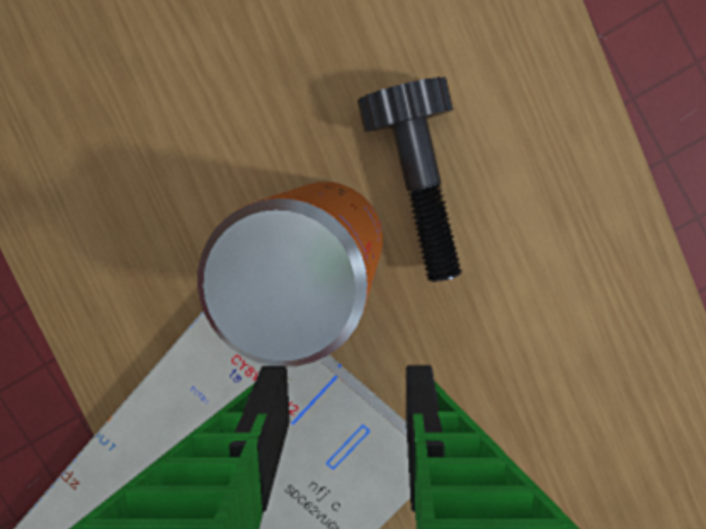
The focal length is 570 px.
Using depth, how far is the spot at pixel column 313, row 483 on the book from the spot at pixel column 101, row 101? About 25.7 cm.
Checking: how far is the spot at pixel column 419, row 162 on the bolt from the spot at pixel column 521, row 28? About 9.8 cm.
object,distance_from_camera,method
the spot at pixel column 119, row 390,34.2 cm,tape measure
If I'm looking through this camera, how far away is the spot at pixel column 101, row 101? About 30.9 cm.
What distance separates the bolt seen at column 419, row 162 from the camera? About 26.7 cm.
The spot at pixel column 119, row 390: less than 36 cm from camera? Yes.
